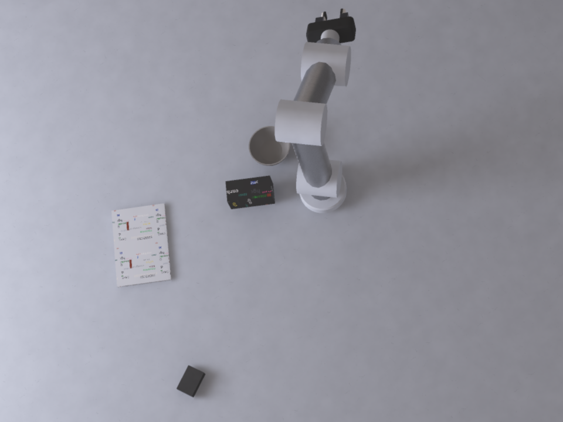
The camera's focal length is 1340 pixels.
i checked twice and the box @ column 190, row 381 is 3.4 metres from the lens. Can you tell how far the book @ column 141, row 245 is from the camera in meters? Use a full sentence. The z-distance from the camera to the book @ column 141, row 245 is 3.54 meters.
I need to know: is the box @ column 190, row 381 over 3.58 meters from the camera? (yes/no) no
